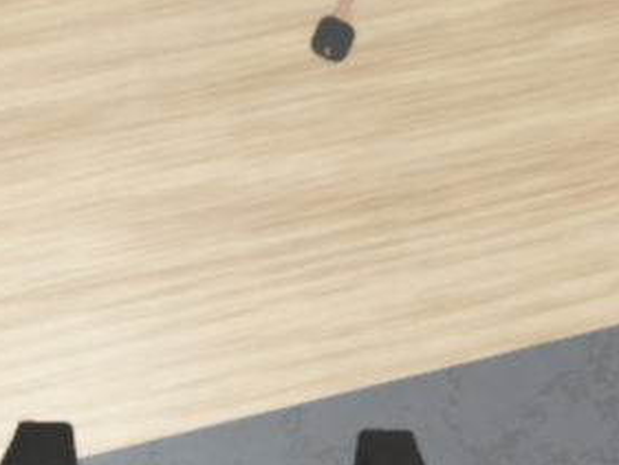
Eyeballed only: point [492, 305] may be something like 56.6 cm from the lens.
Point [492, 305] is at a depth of 43.7 cm.
